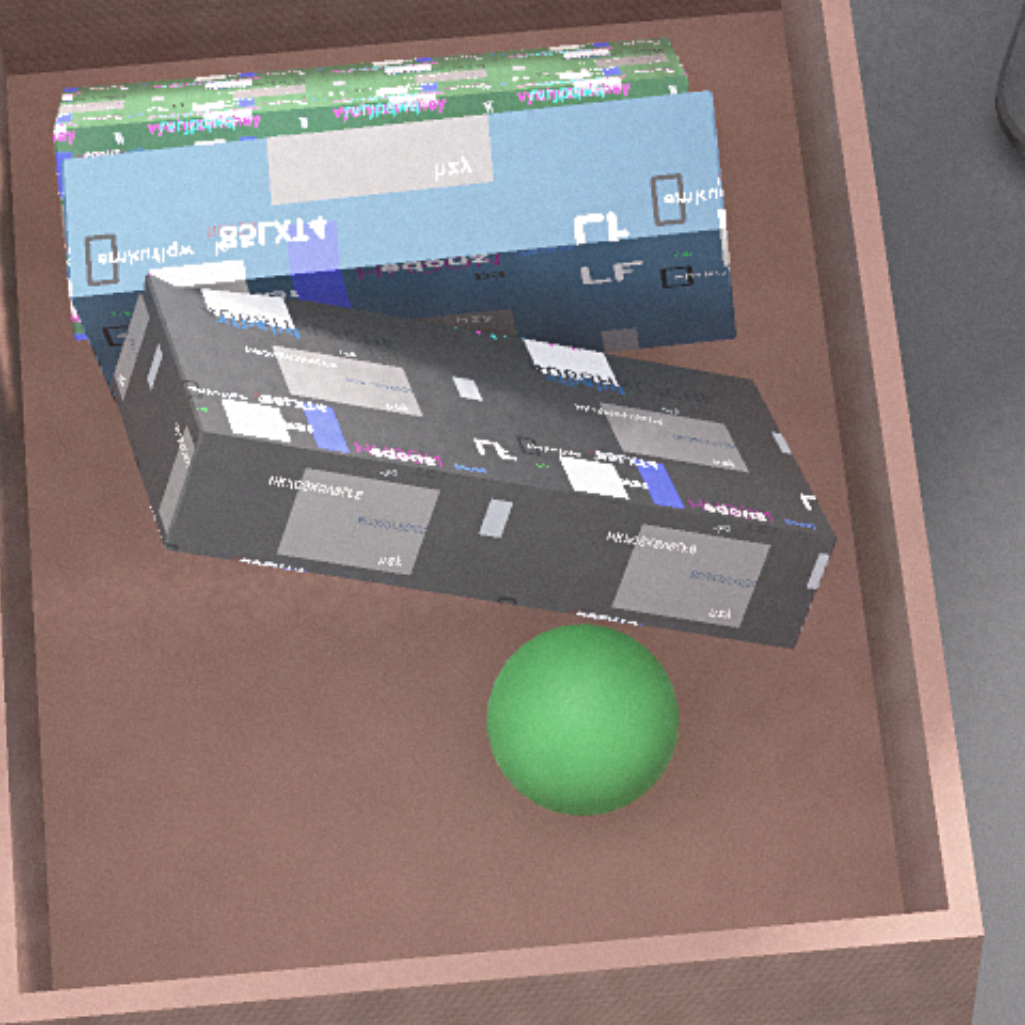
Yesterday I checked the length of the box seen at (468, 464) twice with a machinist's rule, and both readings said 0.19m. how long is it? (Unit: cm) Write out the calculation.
Actual span = 19.0 cm (as stated)
There's nothing to calculate: the length is 19.0 cm.
